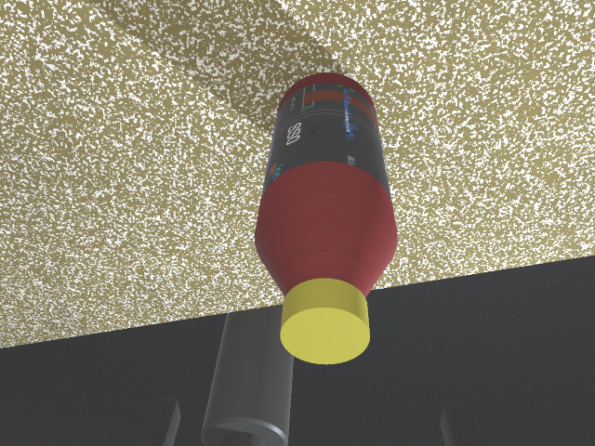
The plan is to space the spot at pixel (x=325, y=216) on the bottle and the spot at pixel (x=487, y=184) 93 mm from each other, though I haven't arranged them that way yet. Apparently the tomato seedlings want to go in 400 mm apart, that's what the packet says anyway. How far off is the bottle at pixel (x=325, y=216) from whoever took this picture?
The range from the camera to the bottle at pixel (x=325, y=216) is 174 mm.

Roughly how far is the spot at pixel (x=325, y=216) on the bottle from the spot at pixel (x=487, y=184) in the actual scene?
The distance from the spot at pixel (x=325, y=216) on the bottle to the spot at pixel (x=487, y=184) is 176 mm.

